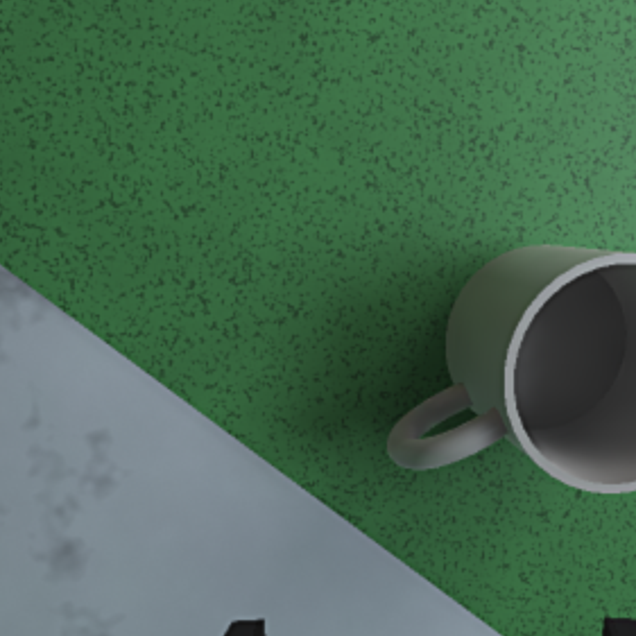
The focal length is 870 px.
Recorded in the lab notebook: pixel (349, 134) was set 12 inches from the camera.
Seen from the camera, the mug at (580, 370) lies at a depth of 13 inches.
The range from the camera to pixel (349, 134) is 12 inches.
